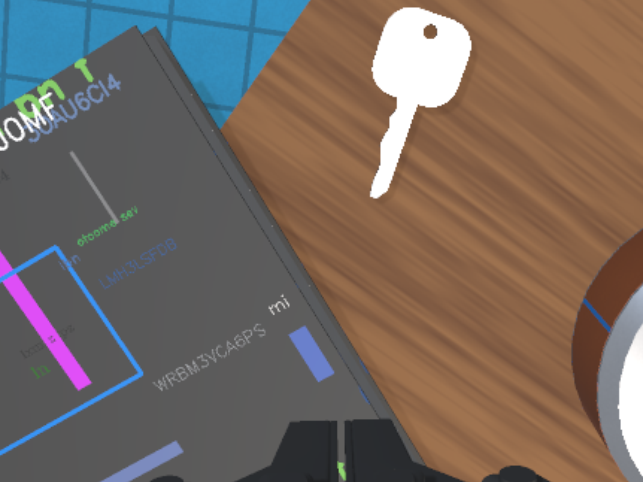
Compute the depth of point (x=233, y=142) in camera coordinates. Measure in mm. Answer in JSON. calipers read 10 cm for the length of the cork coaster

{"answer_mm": 226}

